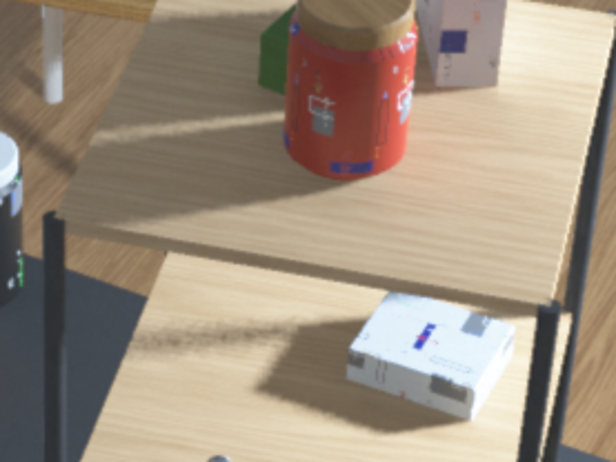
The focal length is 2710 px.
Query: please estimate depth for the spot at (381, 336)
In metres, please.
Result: The z-distance from the camera to the spot at (381, 336) is 1.75 m.
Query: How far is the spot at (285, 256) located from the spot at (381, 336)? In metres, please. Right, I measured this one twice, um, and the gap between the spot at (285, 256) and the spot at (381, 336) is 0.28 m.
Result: The direct distance between the spot at (285, 256) and the spot at (381, 336) works out to 0.28 m.
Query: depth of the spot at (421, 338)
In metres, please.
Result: The spot at (421, 338) is at a depth of 1.71 m.
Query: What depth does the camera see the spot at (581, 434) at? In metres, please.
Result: The camera is separated from the spot at (581, 434) by 3.36 m.
